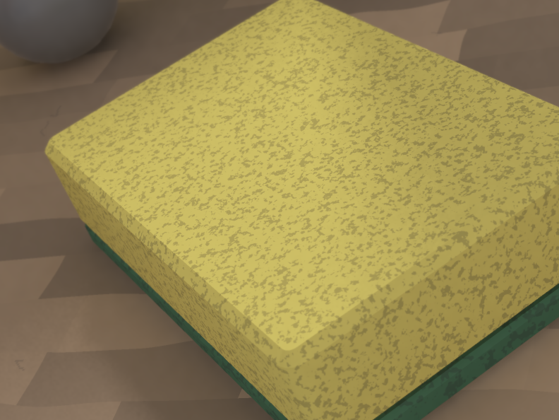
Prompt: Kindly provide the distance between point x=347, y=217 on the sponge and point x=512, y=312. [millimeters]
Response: 34 millimeters

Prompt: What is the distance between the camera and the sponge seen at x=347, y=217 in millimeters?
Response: 232 millimeters

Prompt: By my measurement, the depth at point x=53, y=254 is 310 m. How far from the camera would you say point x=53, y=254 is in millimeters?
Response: About 313 millimeters, going by the photo. Is 310 m a typo?

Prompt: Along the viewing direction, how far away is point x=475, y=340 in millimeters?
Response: 226 millimeters

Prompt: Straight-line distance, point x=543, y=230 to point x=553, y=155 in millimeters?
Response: 14 millimeters

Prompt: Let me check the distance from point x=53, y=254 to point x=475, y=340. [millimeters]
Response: 125 millimeters

